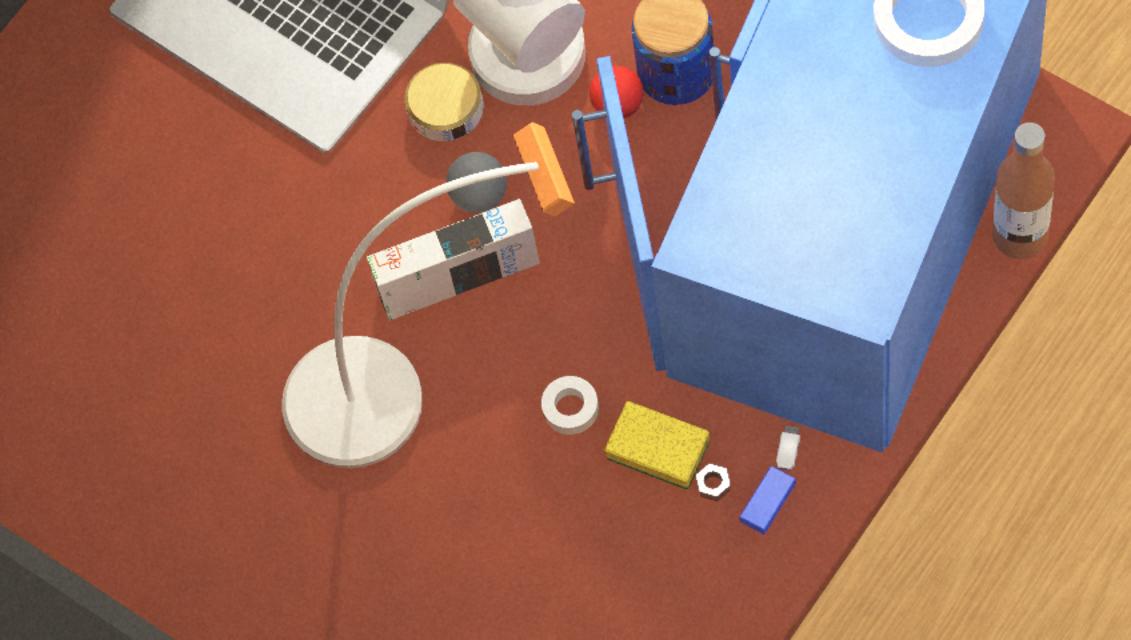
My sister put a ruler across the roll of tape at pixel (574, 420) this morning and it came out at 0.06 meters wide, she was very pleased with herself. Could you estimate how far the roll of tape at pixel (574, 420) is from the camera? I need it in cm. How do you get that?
Actual size: about 6.0 cm (from the question)
Opposite edges: (542, 405), (598, 405)
Apparent size = 598 - 542 = 56 px
Focal length: about 3310 px
Depth = focal length * actual size / apparent size = 3310 * 6.0 / 56 = 354.6 cm
